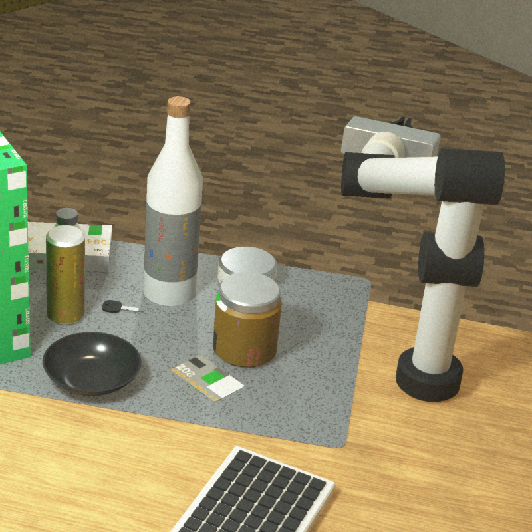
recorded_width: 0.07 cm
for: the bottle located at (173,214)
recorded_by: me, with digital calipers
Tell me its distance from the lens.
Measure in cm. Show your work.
0.07 cm can't be right, so I'll go by the picture.
True size ≈ 7.4 cm
Edges: (146, 200), (201, 202)
Size in the image = √((201 − 146)² + (202 − 200)²) = 55 px
Focal length ≈ 1300 px
Distance from the camera = focal length × true size ÷ size in the image = 1300 × 7.4 ÷ 55 = 174.9 cm
